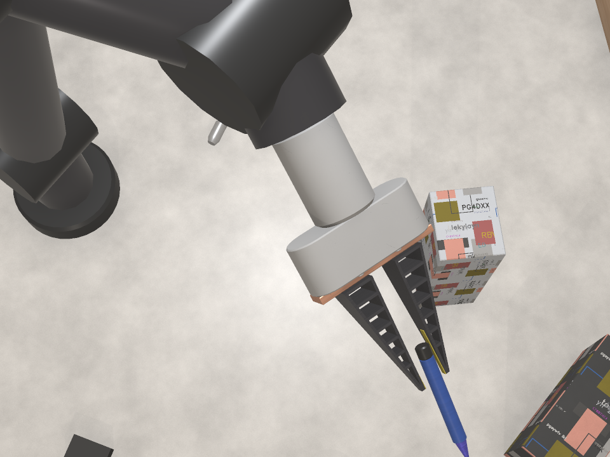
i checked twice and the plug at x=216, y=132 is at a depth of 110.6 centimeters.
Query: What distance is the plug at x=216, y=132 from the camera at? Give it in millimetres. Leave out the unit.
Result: 1106
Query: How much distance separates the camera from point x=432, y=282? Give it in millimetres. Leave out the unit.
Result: 942
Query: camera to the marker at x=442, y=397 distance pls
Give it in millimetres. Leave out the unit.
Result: 668
